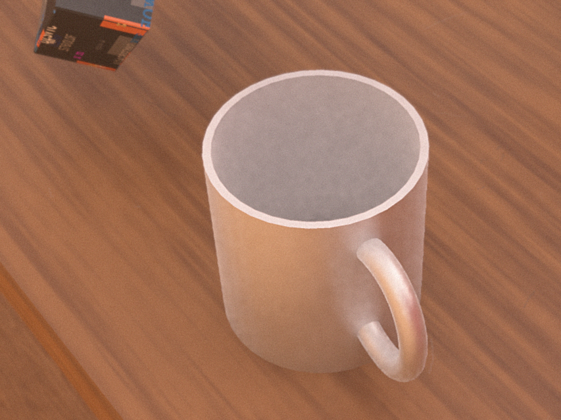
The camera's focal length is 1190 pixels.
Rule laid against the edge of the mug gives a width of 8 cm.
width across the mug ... 8 cm.
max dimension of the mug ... 12 cm.
